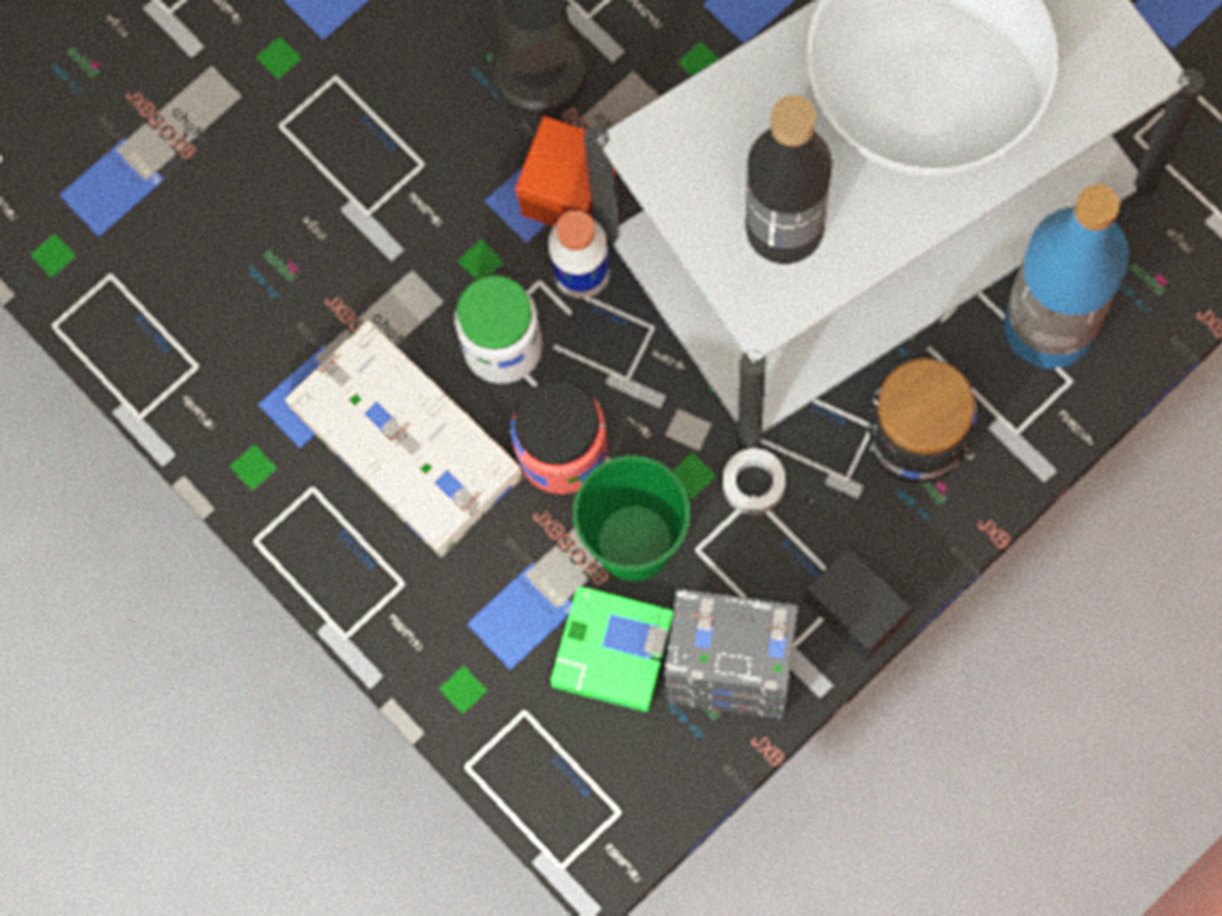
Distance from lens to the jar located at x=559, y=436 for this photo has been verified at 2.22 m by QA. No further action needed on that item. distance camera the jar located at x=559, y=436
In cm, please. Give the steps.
Depth = 222.0 cm, as given
Answer: 222.0 cm
